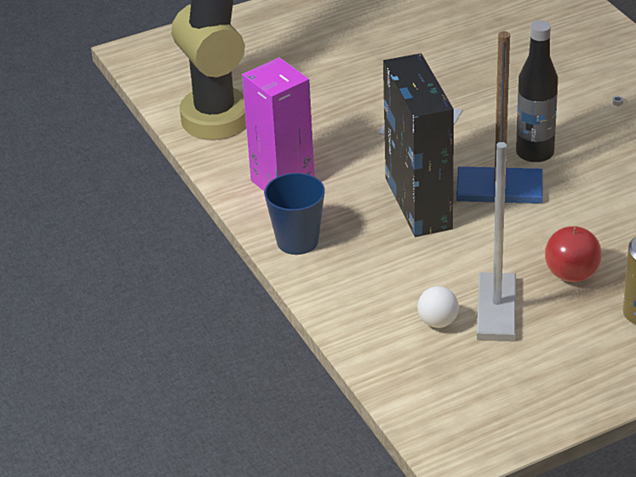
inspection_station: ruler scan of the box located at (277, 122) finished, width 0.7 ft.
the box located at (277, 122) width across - 0.7 ft
